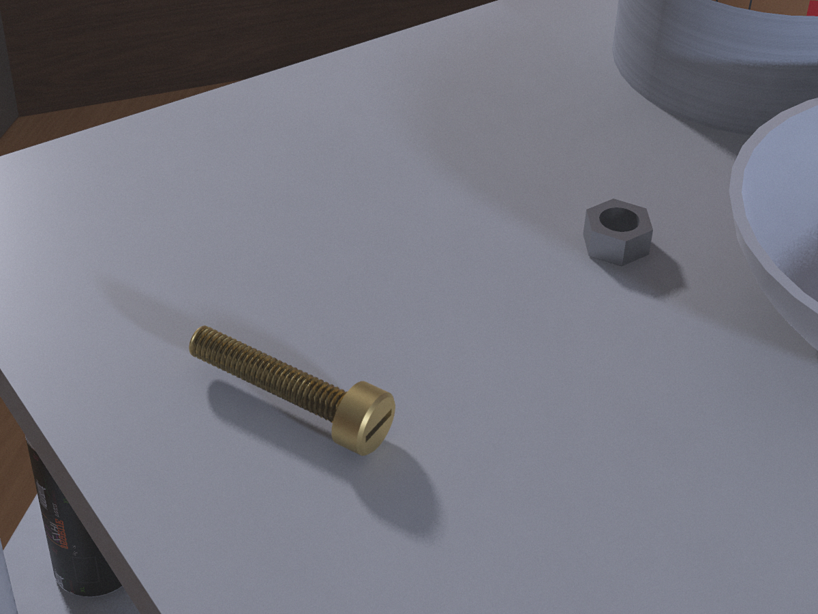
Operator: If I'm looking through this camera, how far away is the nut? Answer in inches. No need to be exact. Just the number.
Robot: 15
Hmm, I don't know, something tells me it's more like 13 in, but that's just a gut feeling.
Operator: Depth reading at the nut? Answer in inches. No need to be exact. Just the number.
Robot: 15
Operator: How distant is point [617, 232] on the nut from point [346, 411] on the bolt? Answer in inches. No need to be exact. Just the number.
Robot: 4
